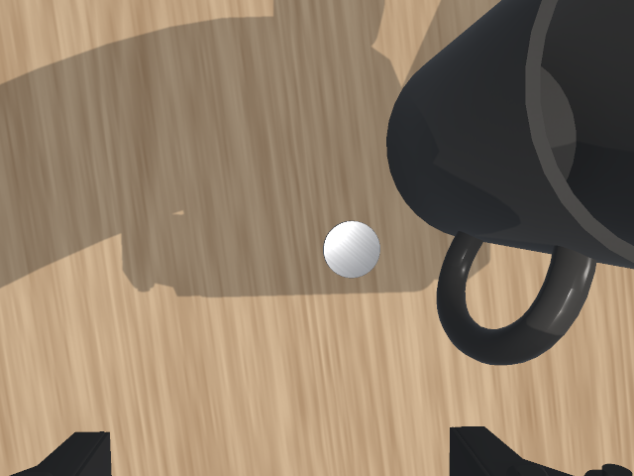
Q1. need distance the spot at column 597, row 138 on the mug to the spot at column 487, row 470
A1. 0.155 metres

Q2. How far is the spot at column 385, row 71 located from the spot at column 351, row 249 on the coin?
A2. 0.074 metres

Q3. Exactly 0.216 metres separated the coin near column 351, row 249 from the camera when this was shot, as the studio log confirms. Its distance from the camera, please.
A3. 0.216 metres

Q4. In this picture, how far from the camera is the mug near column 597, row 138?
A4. 0.207 metres

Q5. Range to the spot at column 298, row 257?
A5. 0.216 metres

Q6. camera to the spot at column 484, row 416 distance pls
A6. 0.23 metres

